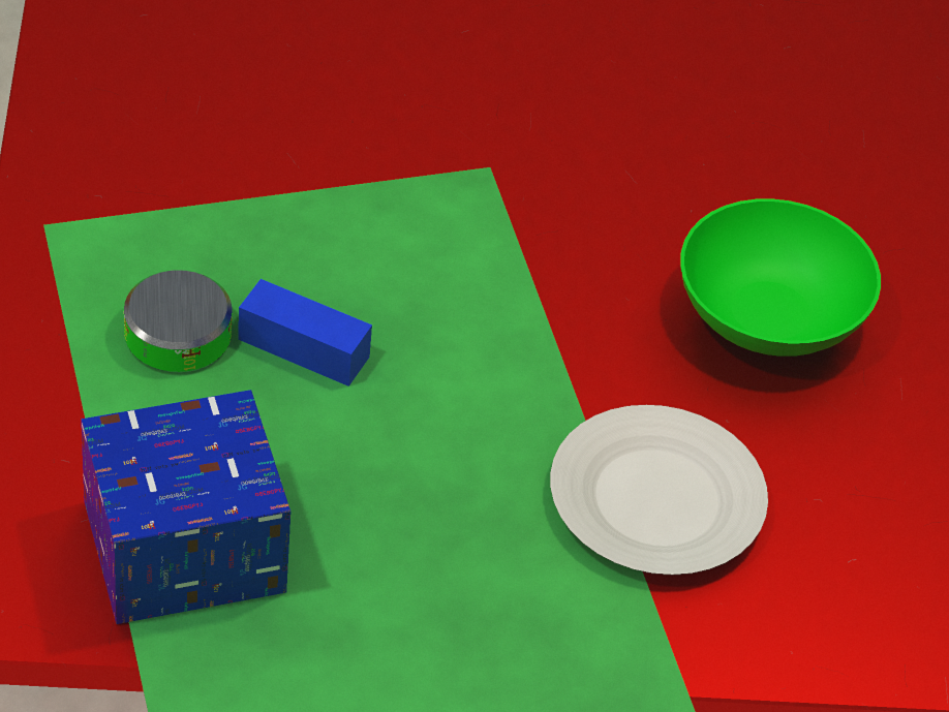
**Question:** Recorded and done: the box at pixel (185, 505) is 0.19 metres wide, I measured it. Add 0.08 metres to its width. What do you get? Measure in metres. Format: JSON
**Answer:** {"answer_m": 0.27}

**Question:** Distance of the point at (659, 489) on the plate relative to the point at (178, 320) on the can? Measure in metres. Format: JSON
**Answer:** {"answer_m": 0.52}

